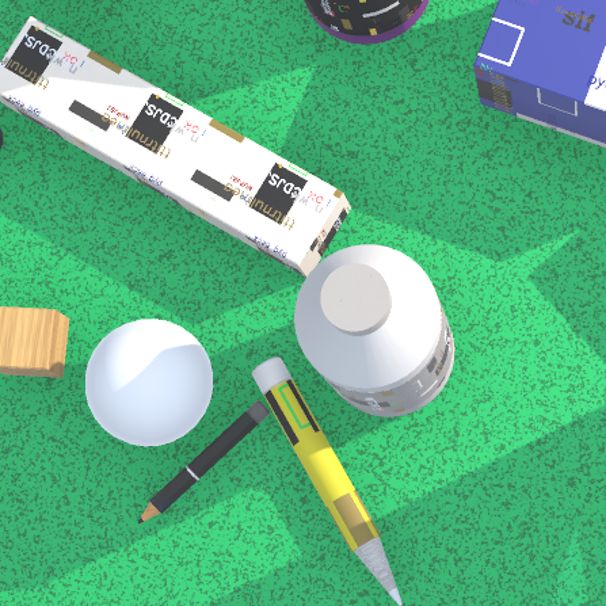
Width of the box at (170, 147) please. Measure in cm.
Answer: 4.5 centimetres.
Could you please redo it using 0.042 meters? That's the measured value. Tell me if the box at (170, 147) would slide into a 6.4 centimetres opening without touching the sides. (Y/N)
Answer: Y.
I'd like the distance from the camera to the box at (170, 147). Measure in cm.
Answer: 93.7 centimetres.
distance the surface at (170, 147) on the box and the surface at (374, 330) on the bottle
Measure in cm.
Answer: 18.1 centimetres.
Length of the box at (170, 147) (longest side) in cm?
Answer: 17.9 centimetres.
